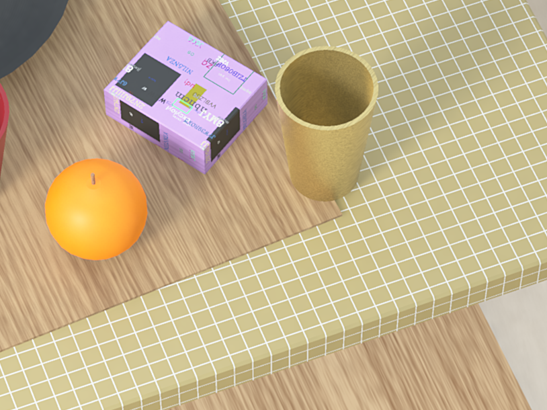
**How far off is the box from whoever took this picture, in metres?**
1.76 m

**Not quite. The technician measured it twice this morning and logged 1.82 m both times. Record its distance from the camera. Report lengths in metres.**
1.82 m

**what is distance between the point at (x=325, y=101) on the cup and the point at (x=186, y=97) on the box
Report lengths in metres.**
0.1 m

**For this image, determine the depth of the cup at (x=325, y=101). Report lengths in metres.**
1.8 m

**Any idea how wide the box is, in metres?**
0.09 m

